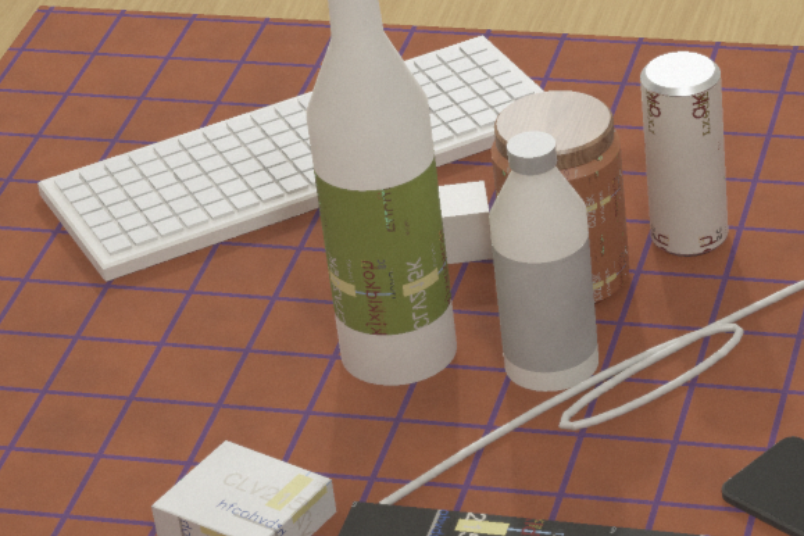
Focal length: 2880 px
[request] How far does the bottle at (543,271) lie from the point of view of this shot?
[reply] About 179 cm
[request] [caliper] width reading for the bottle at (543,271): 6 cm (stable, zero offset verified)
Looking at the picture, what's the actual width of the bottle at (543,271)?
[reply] 6 cm
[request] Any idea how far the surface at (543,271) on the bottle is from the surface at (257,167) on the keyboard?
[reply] About 35 cm
